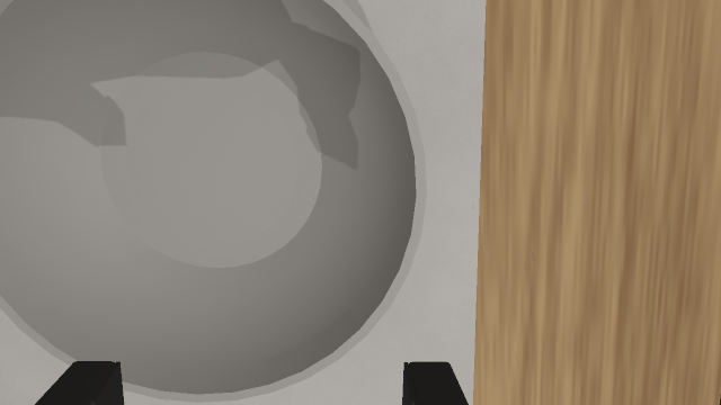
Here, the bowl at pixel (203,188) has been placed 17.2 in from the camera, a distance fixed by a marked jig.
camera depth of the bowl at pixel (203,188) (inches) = 17.2
